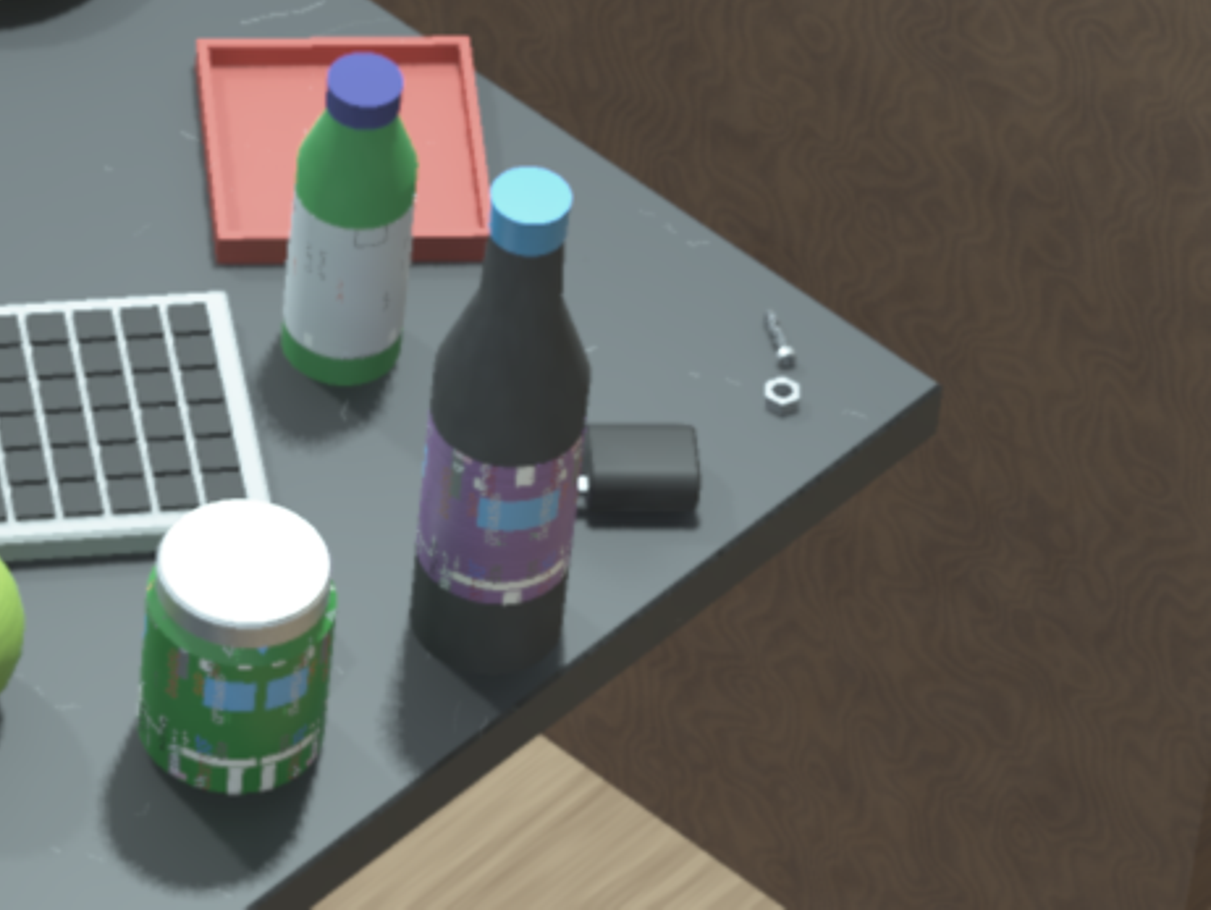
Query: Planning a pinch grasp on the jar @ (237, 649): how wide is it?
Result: About 0.07m across.
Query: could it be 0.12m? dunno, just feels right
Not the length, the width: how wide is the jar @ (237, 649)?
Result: I'd say 0.07m.
